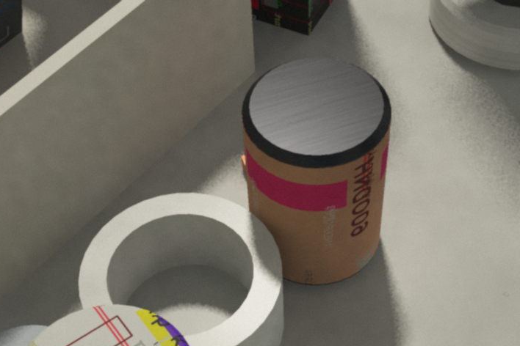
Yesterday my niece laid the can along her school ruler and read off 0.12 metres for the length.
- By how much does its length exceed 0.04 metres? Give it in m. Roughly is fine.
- That comes to 0.08 metres.
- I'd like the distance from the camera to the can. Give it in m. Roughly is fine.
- That's 0.45 metres.
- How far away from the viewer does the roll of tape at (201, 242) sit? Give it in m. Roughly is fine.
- It's 0.53 metres away.
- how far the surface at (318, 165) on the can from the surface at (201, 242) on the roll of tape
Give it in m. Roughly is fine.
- Straight line: 0.1 metres.
